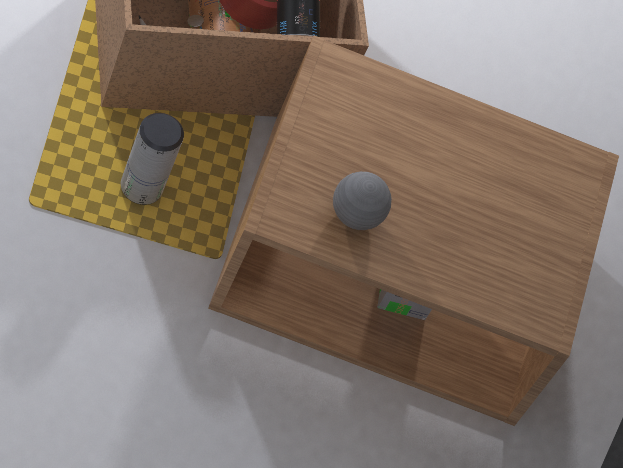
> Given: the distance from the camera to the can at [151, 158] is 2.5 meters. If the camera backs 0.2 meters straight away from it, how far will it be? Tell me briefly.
That comes to 2.7 meters.
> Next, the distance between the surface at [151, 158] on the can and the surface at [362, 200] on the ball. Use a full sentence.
The Euclidean distance from the surface at [151, 158] on the can to the surface at [362, 200] on the ball measures 0.27 meters.
